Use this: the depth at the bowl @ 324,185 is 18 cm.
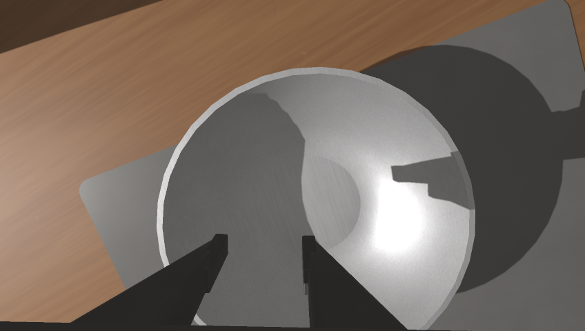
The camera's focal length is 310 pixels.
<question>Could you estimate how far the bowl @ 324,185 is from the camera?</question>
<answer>18 cm</answer>
